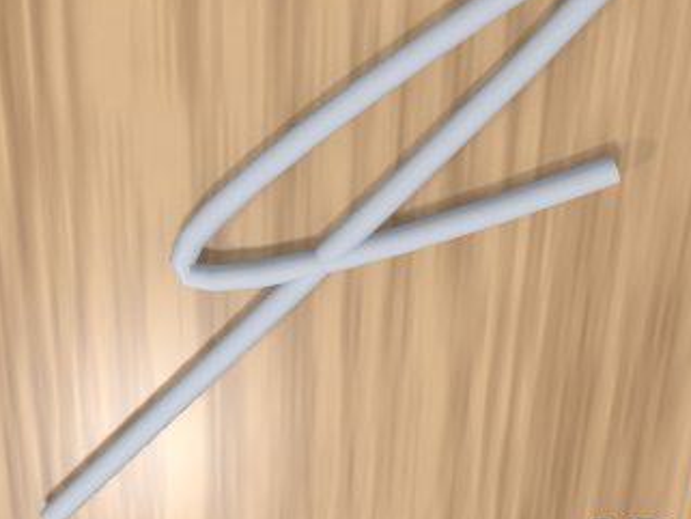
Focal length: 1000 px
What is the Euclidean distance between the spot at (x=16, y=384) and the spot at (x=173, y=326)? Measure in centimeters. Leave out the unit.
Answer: 4.6
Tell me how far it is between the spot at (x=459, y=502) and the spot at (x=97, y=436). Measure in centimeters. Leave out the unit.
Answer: 10.1
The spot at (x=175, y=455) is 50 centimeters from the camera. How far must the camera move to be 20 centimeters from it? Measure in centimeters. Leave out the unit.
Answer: 30
